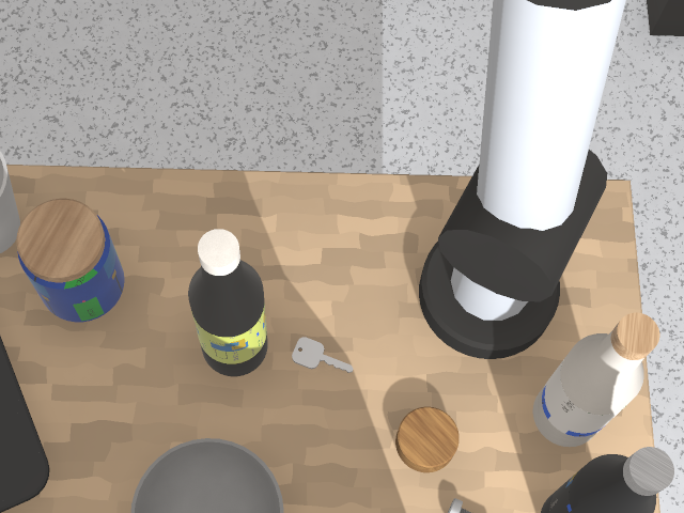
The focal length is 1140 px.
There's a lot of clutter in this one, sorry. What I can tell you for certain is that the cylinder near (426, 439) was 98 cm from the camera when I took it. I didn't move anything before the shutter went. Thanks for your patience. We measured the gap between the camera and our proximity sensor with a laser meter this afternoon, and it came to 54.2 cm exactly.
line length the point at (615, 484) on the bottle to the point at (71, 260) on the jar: 46.1 cm
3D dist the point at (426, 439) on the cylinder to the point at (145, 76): 133.5 cm
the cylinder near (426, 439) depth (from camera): 98 cm
